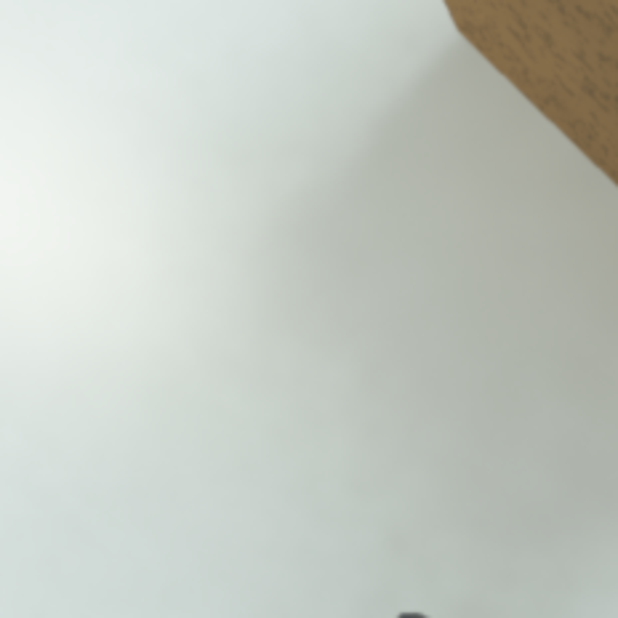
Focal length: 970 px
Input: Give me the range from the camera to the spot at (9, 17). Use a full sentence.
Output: The distance from the camera to the spot at (9, 17) is 227 mm.
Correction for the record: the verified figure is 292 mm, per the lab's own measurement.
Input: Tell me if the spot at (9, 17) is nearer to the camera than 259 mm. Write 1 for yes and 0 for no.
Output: 0
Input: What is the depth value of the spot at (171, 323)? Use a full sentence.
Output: The z-distance from the camera to the spot at (171, 323) is 235 mm.
